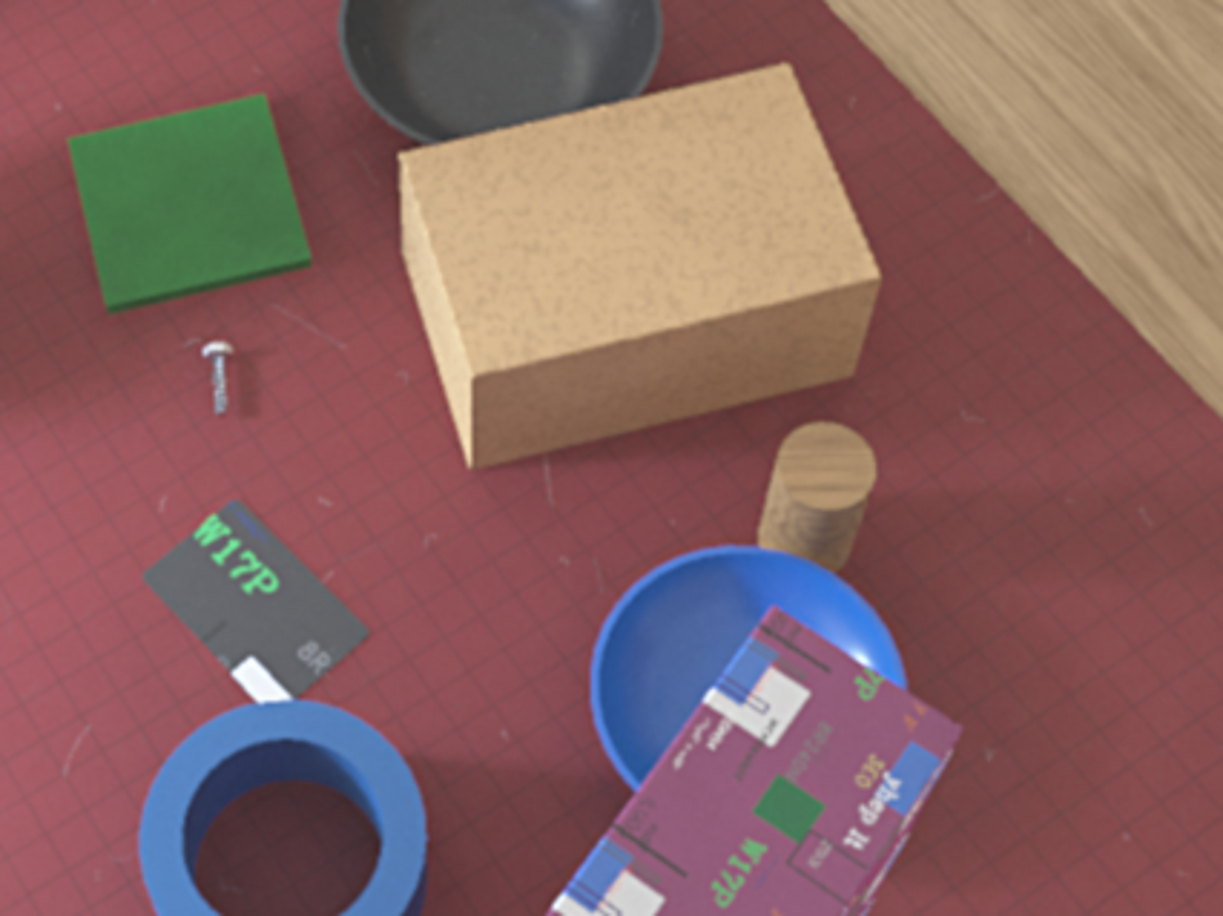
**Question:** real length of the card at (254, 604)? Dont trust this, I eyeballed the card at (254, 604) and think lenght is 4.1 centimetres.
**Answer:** The true length of the card at (254, 604), not its pixel size, is 8.3 centimetres.

